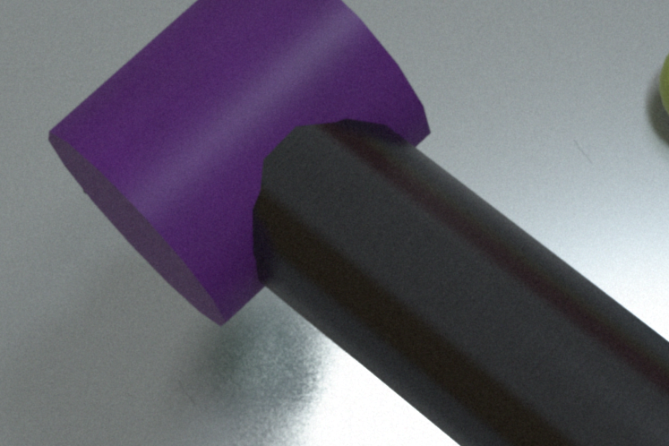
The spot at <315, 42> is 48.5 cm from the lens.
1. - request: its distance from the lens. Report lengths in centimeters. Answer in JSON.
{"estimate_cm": 48.5}
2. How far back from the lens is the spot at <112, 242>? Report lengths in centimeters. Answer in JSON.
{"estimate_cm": 84.5}
